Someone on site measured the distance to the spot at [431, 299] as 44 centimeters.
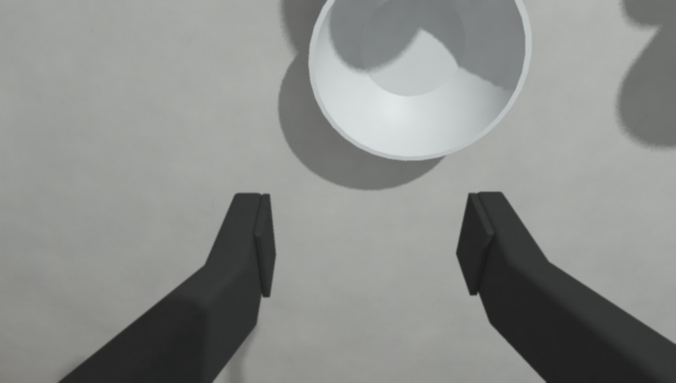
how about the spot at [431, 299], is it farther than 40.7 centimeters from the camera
Yes.
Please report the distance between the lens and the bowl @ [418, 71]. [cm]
Approximately 29.9 centimeters.
